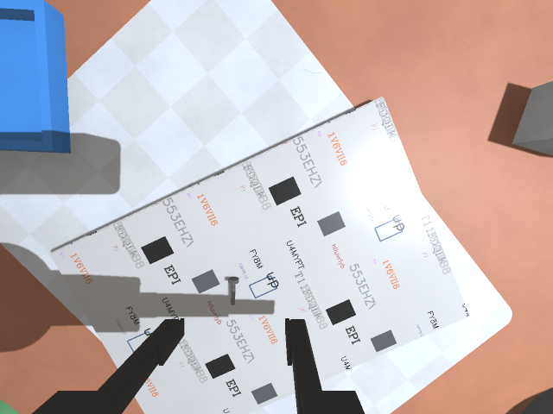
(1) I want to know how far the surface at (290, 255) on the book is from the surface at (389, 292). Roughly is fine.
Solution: approx. 8 centimeters
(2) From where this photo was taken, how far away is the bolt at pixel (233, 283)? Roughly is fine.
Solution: approx. 17 centimeters
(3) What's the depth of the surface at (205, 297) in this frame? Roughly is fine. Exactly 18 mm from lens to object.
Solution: I think there's been a mix-up: it looks like 18 centimeters, not 18 mm.
